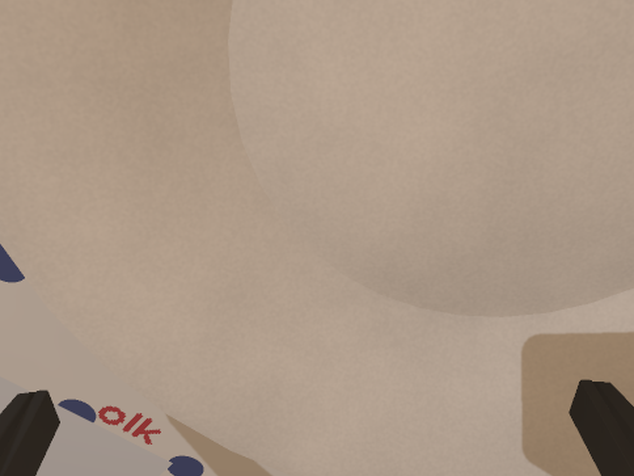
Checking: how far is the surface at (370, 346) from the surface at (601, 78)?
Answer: Estimated: 6.4 cm.
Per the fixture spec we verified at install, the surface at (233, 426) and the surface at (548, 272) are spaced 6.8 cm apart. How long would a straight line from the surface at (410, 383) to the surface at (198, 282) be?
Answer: Straight line: 4.8 cm.
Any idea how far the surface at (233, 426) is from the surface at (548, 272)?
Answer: The stated value is 6.8 cm.
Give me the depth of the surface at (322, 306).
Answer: 10.5 cm.
